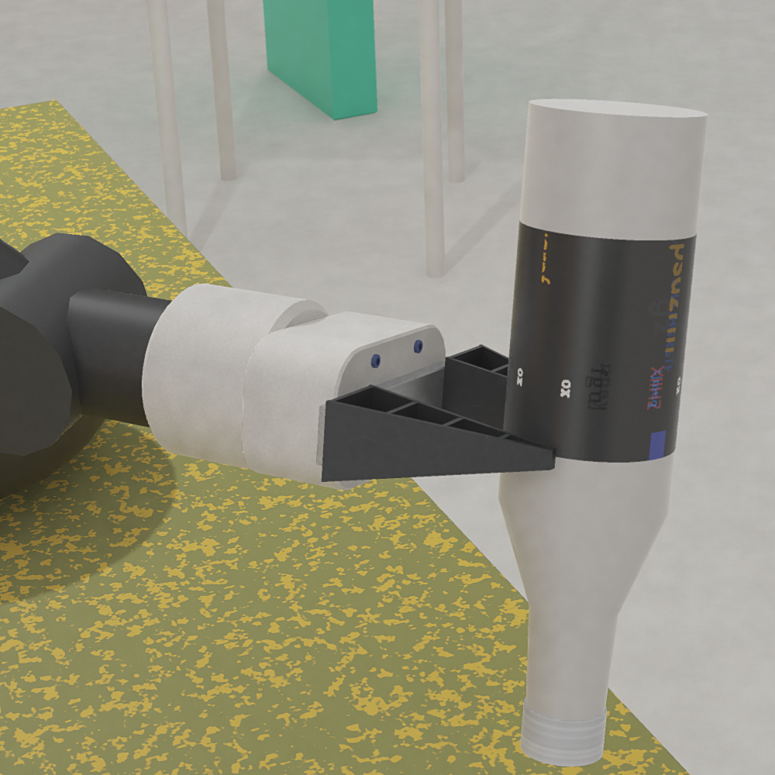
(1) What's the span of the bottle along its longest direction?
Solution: roughly 23.3 cm
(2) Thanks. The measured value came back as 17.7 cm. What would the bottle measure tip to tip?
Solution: 17.7 cm
